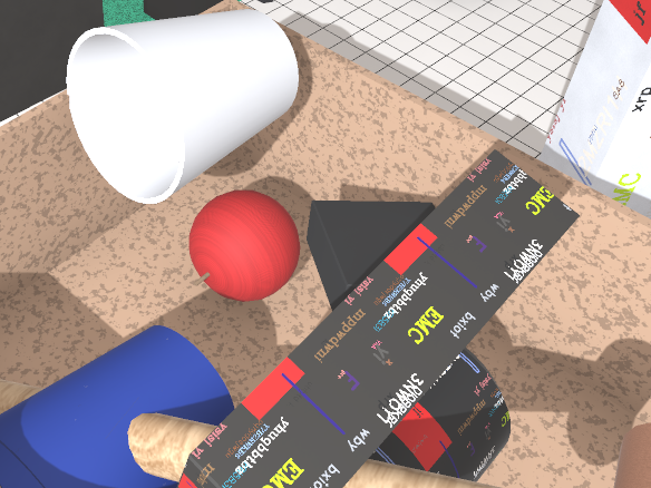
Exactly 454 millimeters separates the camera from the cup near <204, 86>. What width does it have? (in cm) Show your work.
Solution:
Distance = 45.4 cm (from the question)
Edges: (174, 18), (195, 176)
Size in pixels = √((195 − 174)² + (176 − 18)²) = 159 px
Focal length ≈ 840 px
Physical size = distance × size in pixels / focal length = 45.4 × 159 / 840 = 8.6 cm
